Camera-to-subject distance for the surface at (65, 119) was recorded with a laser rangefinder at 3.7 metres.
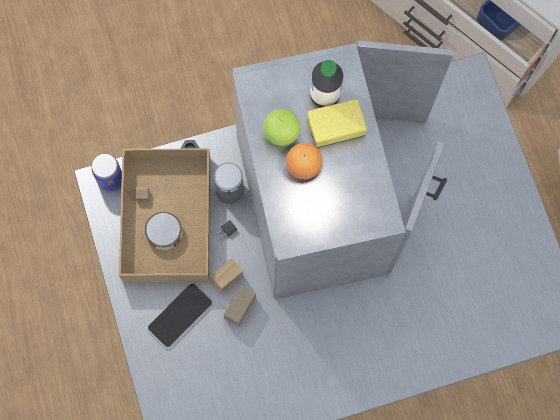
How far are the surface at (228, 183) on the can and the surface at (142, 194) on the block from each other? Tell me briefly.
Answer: 0.2 metres
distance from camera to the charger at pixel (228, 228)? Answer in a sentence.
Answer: That's 2.7 metres.
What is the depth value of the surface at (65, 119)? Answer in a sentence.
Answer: That's 3.7 metres.
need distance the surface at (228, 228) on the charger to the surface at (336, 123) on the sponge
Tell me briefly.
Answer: 0.5 metres
